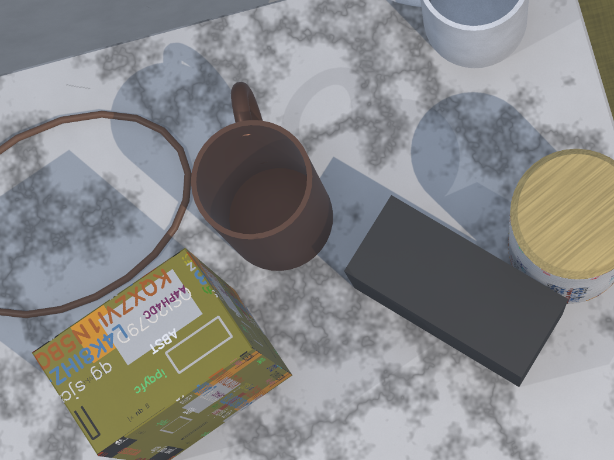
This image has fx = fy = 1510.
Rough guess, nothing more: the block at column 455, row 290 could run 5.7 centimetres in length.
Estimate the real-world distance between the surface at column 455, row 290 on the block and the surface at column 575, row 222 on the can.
Roughly 8.5 centimetres
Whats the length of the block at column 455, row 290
Roughly 12.1 centimetres
